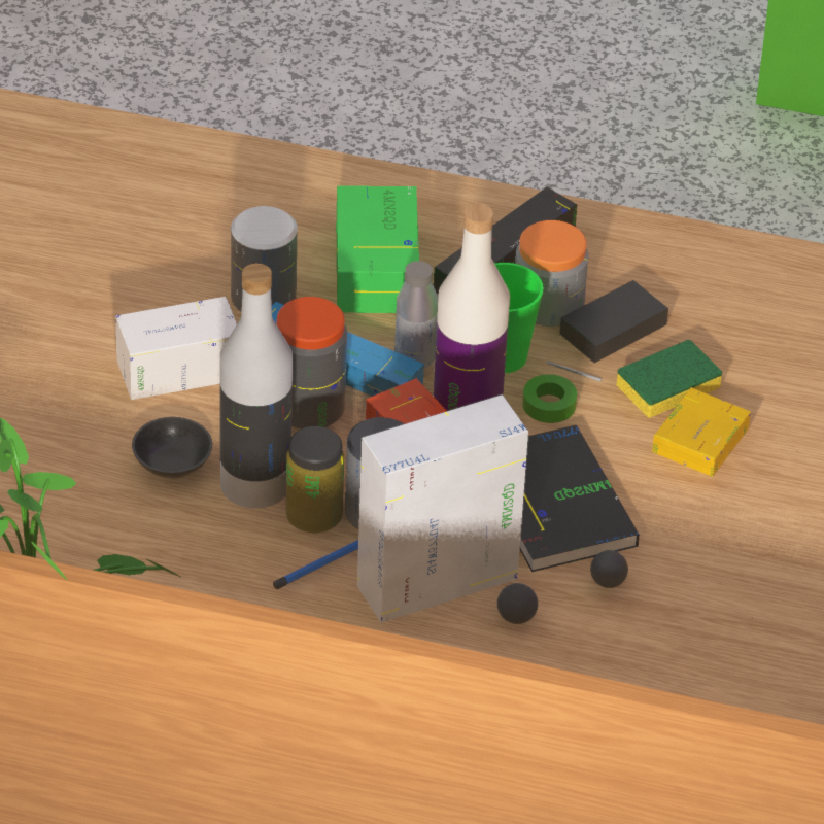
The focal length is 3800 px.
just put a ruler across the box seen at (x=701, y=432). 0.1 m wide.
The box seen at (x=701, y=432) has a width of 0.1 m.
